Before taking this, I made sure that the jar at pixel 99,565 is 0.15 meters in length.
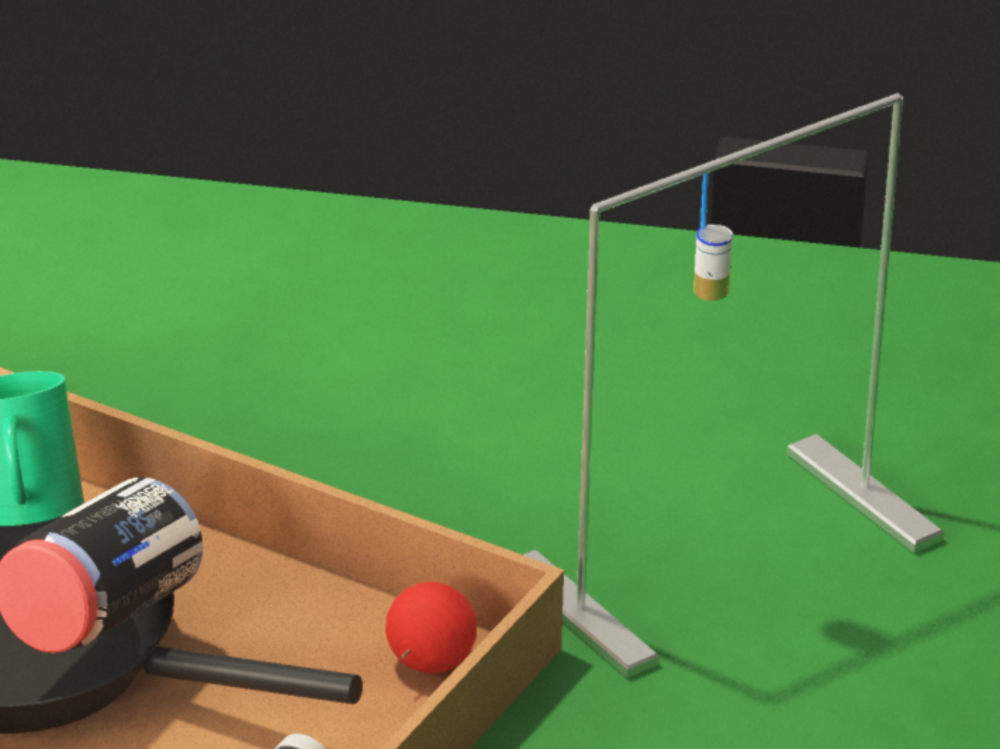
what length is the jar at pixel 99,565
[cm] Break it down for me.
True size ≈ 15.0 cm (as stated)
No estimate is needed, so the answer is 15.0 cm.
